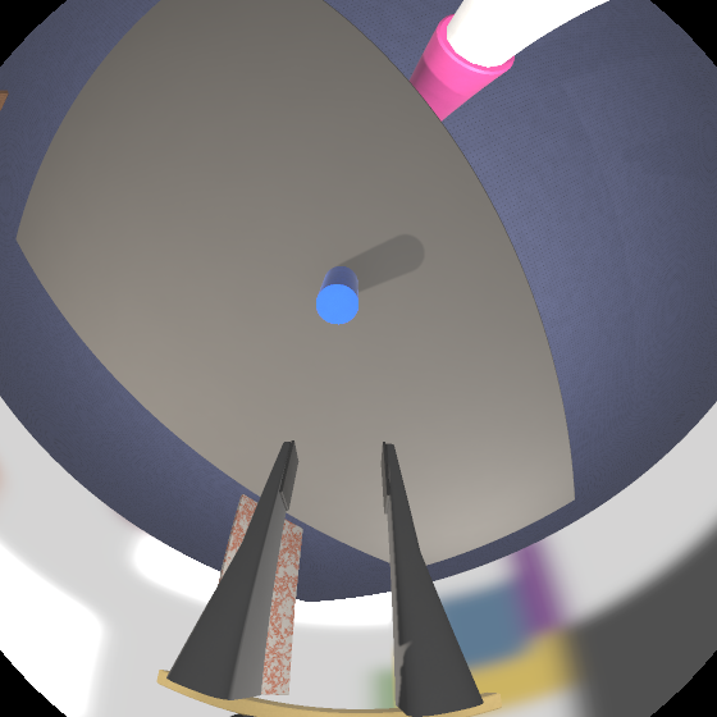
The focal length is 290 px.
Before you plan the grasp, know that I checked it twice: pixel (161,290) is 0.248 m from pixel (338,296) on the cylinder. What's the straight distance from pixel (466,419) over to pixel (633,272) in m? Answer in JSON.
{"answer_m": 1.707}
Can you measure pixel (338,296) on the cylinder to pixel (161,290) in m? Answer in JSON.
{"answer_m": 0.248}
